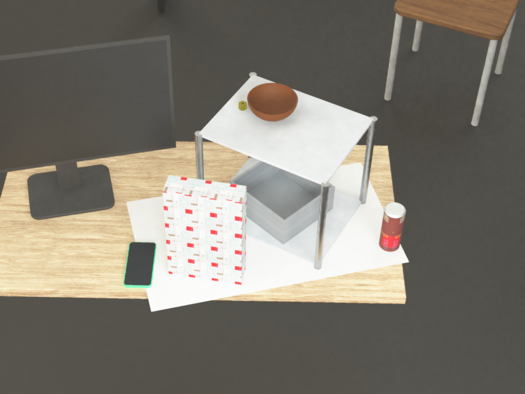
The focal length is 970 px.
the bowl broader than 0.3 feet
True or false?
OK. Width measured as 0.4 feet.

true

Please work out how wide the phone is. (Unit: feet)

approximately 0.2 feet

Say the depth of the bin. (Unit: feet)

approximately 8.4 feet

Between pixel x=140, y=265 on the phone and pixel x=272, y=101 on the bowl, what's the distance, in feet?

approximately 1.7 feet

